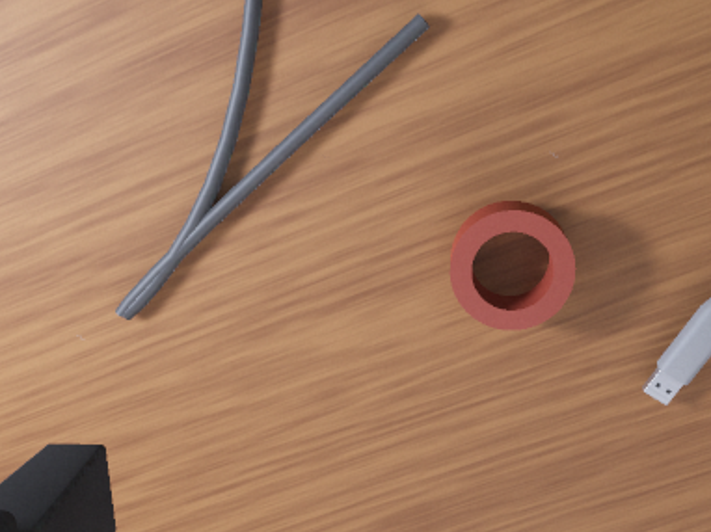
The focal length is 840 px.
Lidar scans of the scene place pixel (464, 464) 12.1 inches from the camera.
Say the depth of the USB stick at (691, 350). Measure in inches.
10.9 inches.
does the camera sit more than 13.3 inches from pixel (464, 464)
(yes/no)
No.
